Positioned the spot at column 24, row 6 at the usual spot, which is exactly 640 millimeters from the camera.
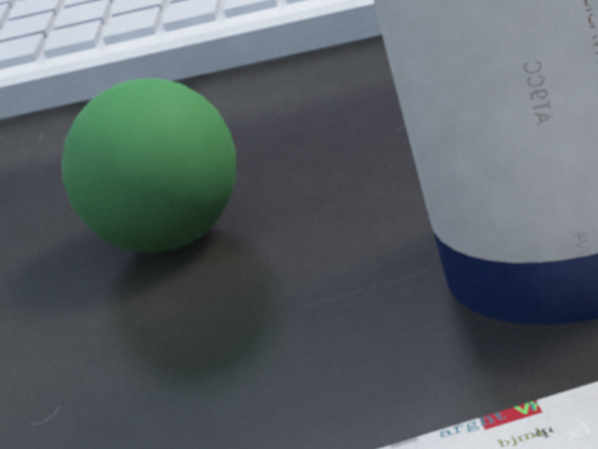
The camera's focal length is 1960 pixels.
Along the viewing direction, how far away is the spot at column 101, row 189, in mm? Depth: 466 millimeters.
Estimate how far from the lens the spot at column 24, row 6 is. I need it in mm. Based on your figure, 640 millimeters.
